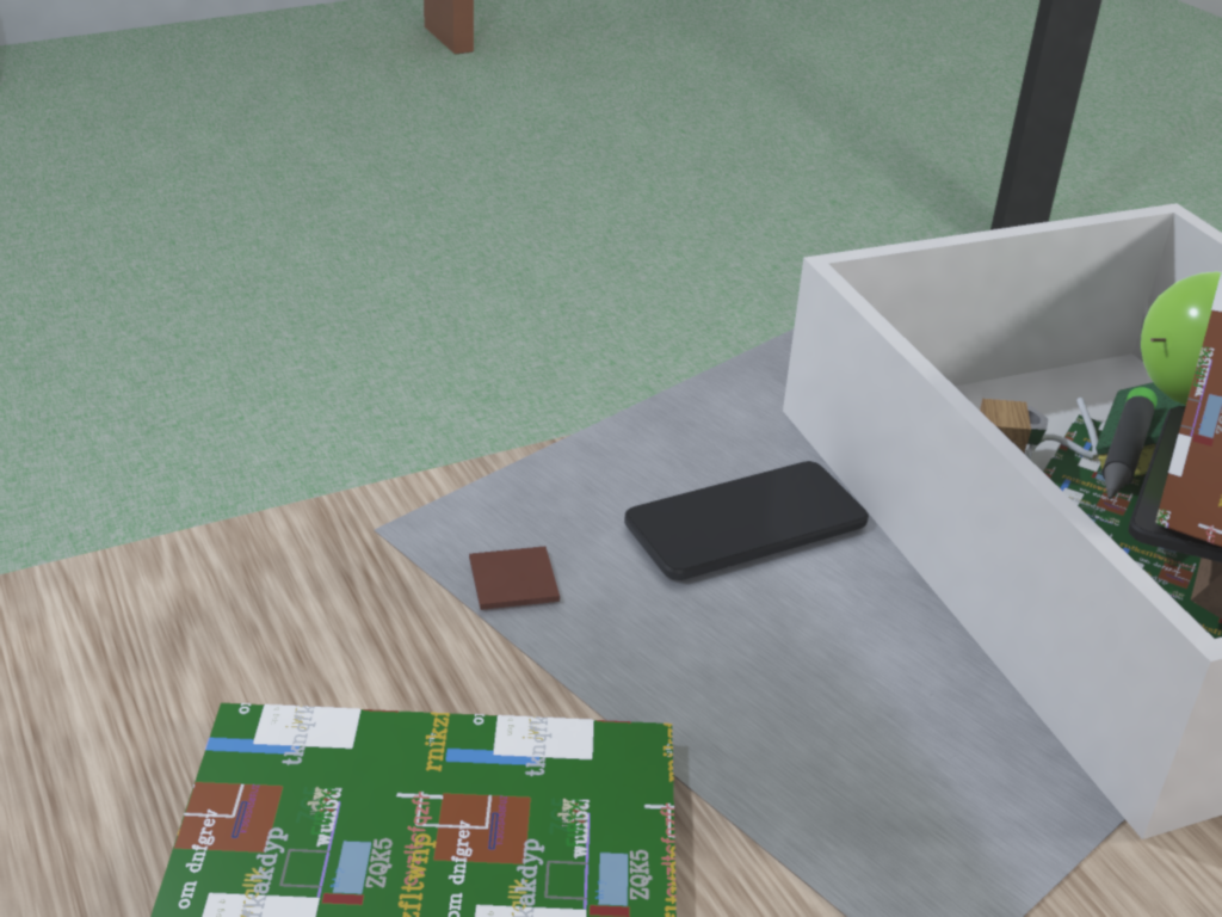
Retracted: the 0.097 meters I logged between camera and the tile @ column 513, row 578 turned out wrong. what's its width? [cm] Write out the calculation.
Distance from the camera ≈ 86.2 cm
Opposite edges: (474, 581), (552, 573)
Size in the image = √((552 - 474)² + (581 - 573)²) = 78 px
Focal length ≈ 1470 px
Real size = distance from the camera × size in the image / focal length = 86.2 × 78 / 1470 = 4.6 cm
